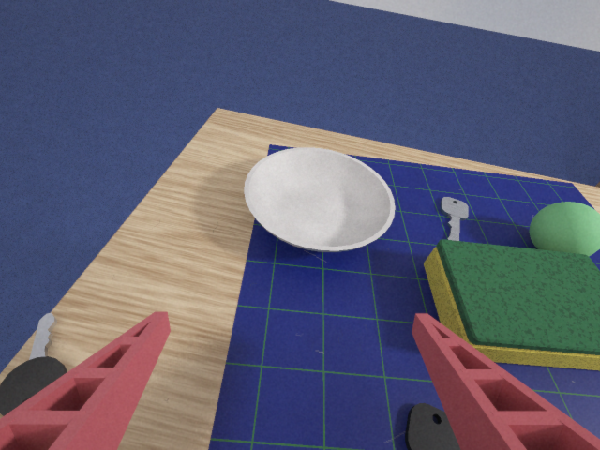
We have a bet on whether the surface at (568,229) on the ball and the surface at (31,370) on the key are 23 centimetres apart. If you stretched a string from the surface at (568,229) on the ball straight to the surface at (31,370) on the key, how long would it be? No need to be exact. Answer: Approximately 30 centimetres.
